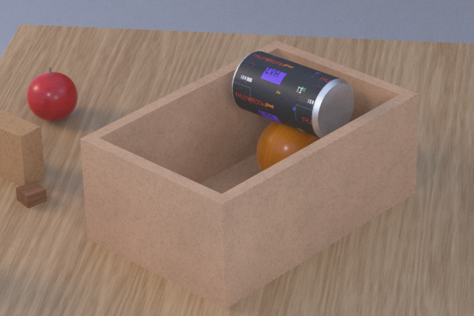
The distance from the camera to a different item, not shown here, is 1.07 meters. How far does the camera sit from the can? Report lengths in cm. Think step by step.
Actual span ≈ 6.4 cm
Edges: (282, 123), (303, 66)
Apparent span = √((303 − 282)² + (123 − 66)²) = 61 px
Focal length ≈ 1880 px
Distance from the camera = focal length × actual span / apparent span = 1880 × 6.4 / 61 = 197.2 cm
